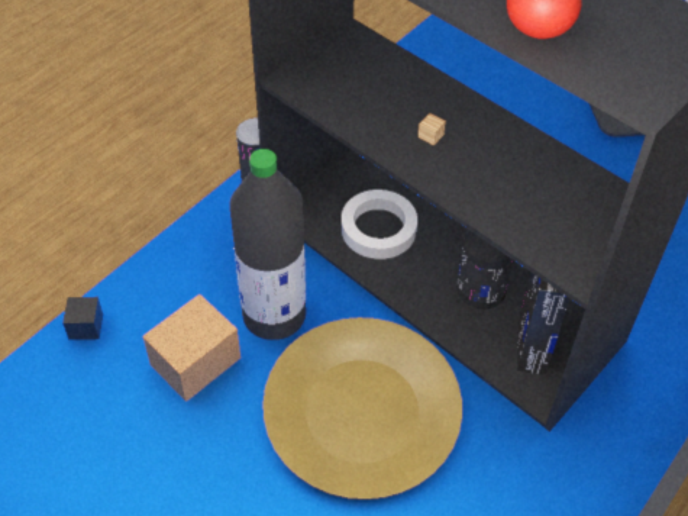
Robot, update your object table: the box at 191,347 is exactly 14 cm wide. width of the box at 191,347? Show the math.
Real size ≈ 14.0 cm (your figure)
So the width is 14.0 cm.
